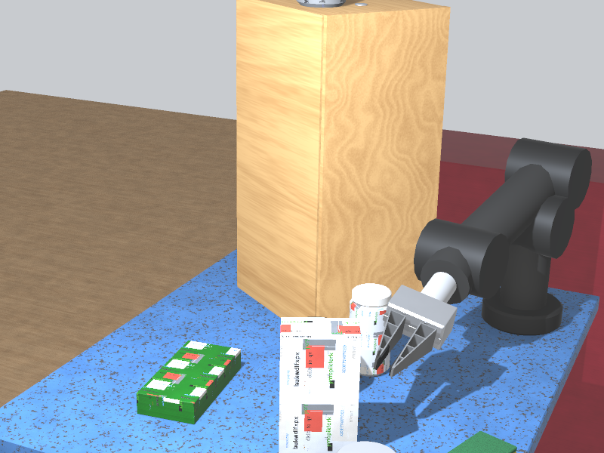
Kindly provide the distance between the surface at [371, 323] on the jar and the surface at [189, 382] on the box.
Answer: 0.3 m
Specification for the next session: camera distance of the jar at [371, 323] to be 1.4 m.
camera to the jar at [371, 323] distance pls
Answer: 1.5 m
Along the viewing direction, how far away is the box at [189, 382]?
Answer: 1.4 m
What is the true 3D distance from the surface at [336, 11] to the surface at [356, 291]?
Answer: 0.4 m
